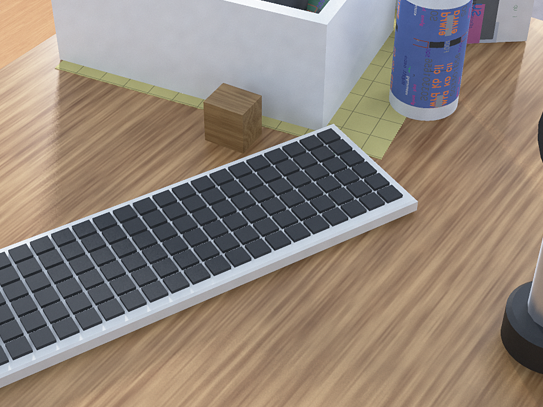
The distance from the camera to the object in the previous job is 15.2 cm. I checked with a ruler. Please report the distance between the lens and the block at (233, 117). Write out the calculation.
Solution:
Real size ≈ 5.9 cm
Endpoints: (203, 108), (261, 127)
Size in the image = √((261 − 203)² + (127 − 108)²) = 61 px
Focal length ≈ 1060 px
Depth = focal length × real size / size in the image = 1060 × 5.9 / 61 = 102.5 cm
